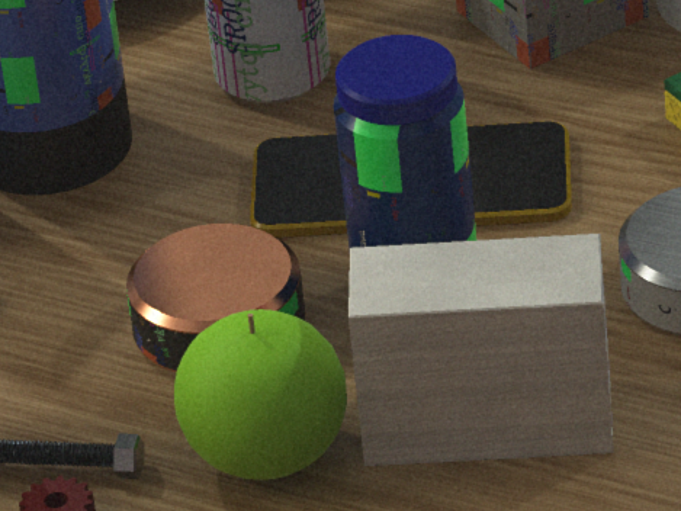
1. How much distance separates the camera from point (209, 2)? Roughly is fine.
approx. 8 feet
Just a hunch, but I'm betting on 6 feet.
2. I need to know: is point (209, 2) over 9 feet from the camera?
no
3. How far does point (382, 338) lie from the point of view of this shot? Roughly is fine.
approx. 7 feet
